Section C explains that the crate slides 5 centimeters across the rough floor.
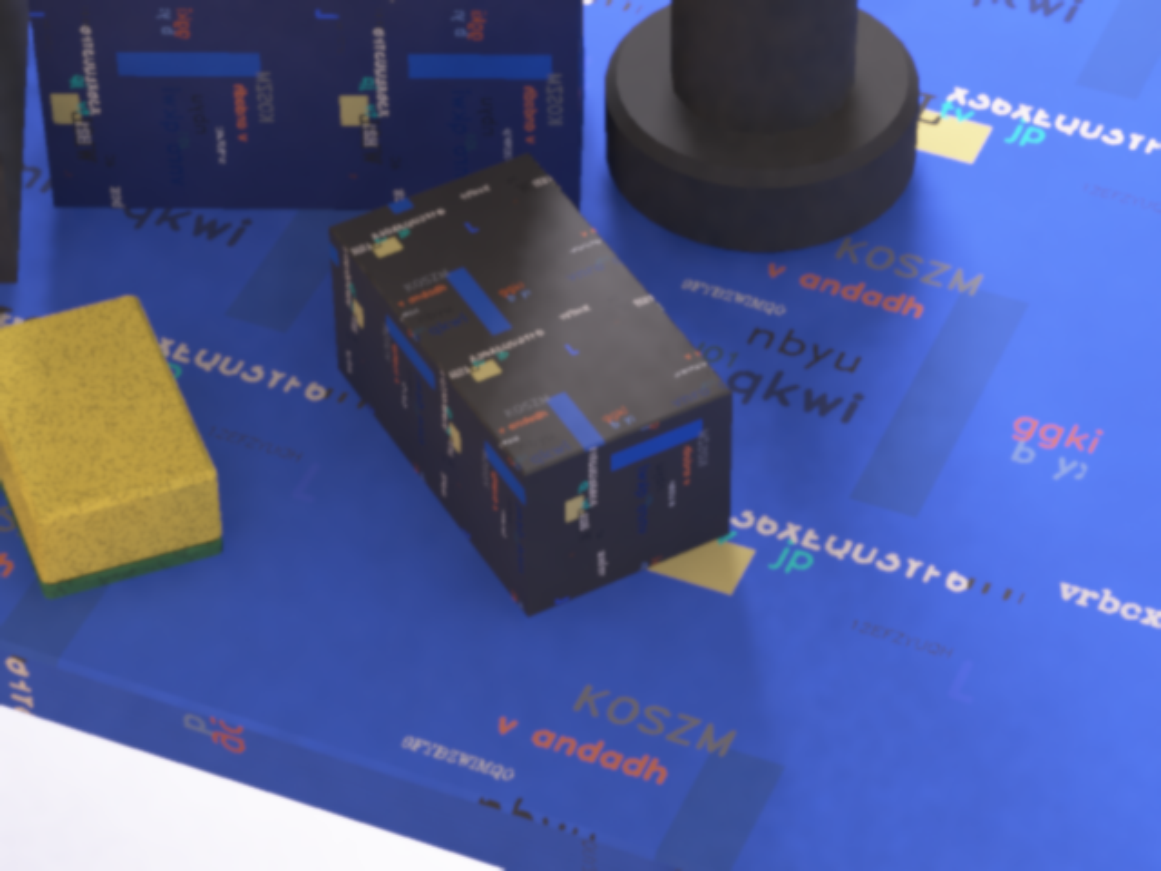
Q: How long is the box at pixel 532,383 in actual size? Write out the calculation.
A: Distance ≈ 133.2 cm
Endpoints: (398, 201), (670, 558)
Apparent span = √((670 − 398)² + (558 − 201)²) = 449 px
Focal length ≈ 4430 px
Actual span = distance × apparent span / focal length = 133.2 × 449 / 4430 = 13.5 cm
